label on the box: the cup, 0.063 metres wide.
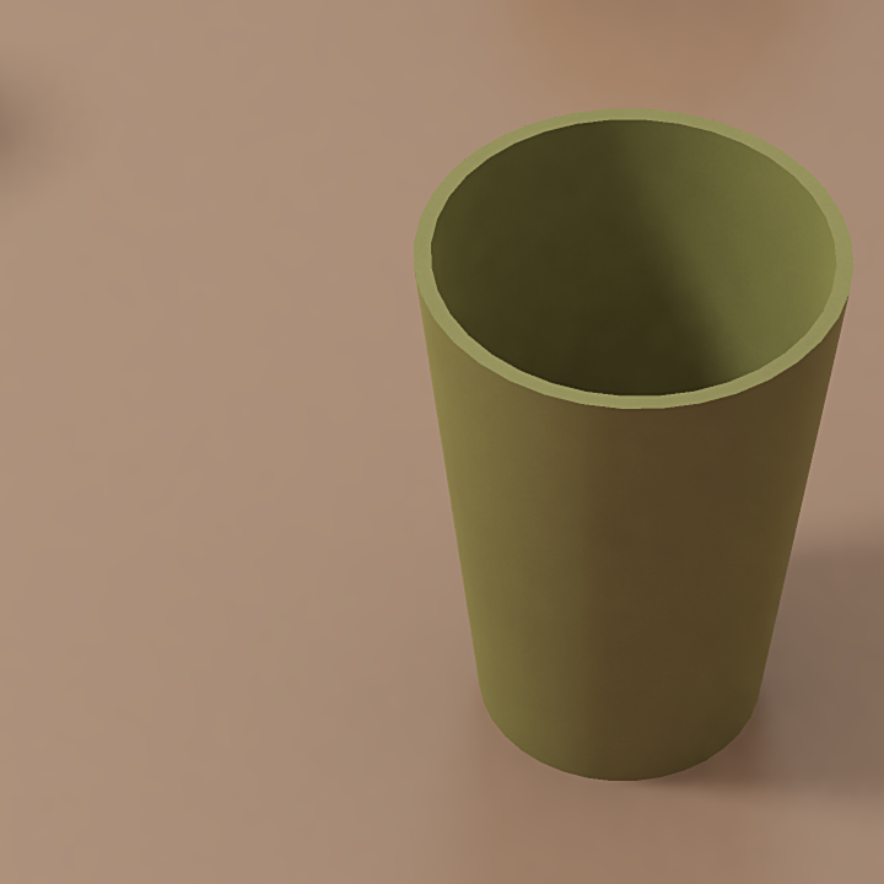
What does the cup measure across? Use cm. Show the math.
Physical span = 6.3 cm (as stated)
No estimate is needed, so the answer is 6.3 cm.
